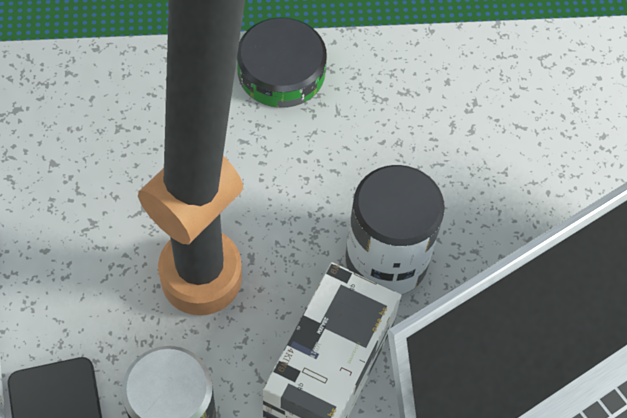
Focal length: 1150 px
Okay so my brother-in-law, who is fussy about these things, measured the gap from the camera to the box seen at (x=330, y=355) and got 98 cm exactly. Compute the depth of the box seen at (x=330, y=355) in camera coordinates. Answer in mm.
980
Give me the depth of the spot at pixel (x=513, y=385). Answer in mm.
977
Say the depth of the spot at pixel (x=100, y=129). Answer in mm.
1169
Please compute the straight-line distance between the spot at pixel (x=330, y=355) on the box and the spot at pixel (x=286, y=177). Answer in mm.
235
